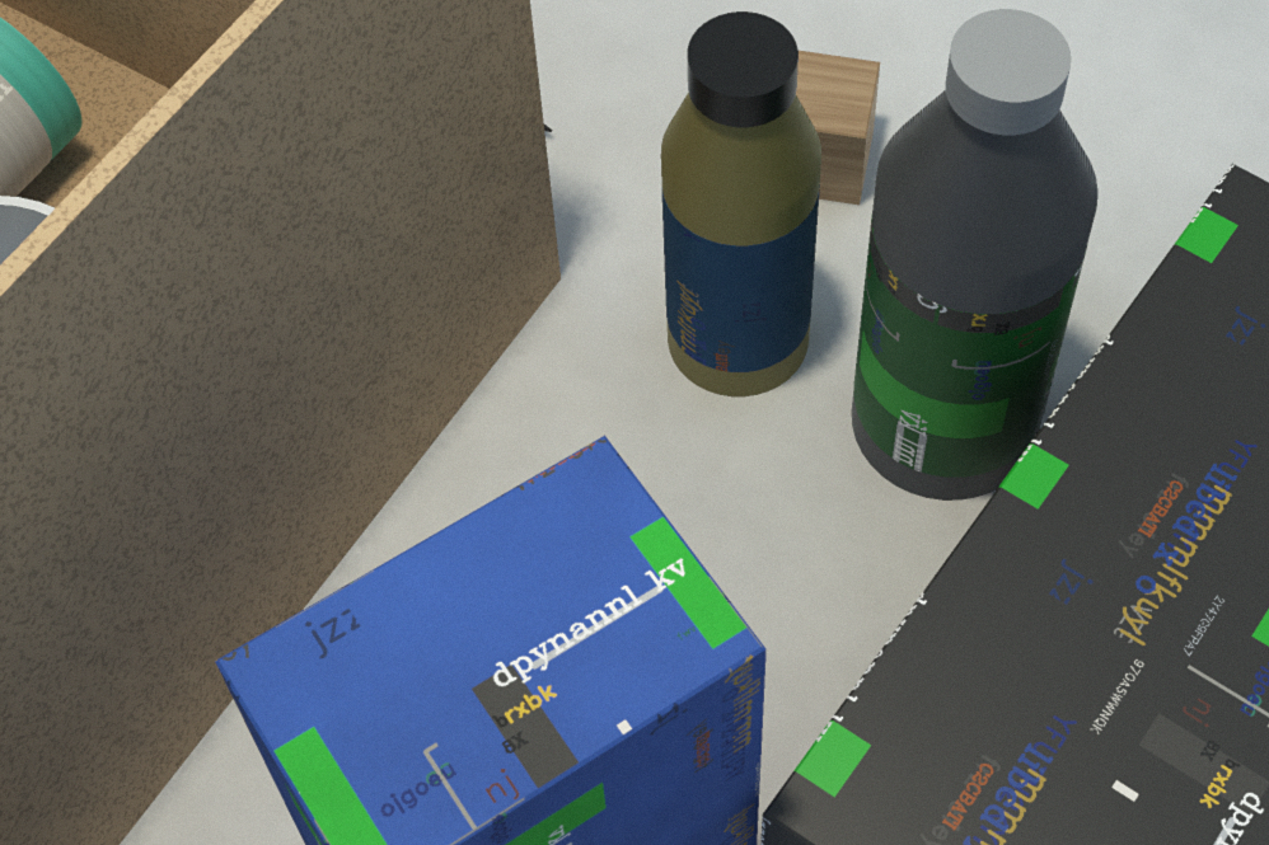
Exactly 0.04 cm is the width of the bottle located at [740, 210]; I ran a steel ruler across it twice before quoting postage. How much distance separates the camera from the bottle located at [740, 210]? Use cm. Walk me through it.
0.04 cm can't be right, so I'll go by the picture.
True size ≈ 4.5 cm
Edge pixels: (663, 203), (818, 203)
Size in pixels = 818 − 663 = 155 px
Focal length ≈ 2100 px
Distance = focal length × true size / size in pixels = 2100 × 4.5 / 155 = 61.0 cm
